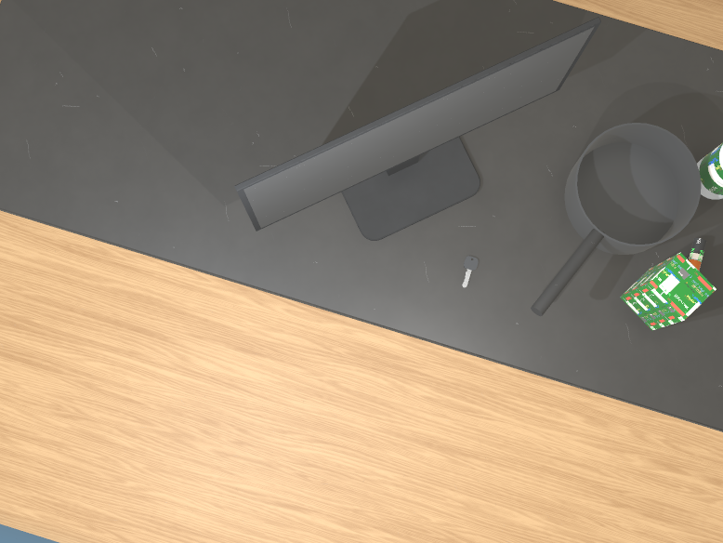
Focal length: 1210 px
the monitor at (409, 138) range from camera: 1.77m.
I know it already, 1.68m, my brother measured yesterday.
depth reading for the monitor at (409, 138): 1.68m.
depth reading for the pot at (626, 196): 1.94m.
